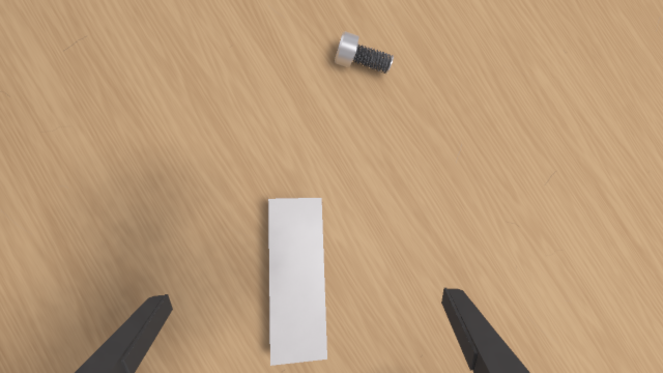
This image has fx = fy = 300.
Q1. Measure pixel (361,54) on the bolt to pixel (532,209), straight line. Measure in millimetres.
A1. 248 mm.

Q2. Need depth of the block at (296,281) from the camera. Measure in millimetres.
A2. 254 mm.

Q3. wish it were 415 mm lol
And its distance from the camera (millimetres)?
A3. 254 mm.

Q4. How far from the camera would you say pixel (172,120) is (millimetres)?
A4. 283 mm.

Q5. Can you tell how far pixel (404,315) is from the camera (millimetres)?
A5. 292 mm.

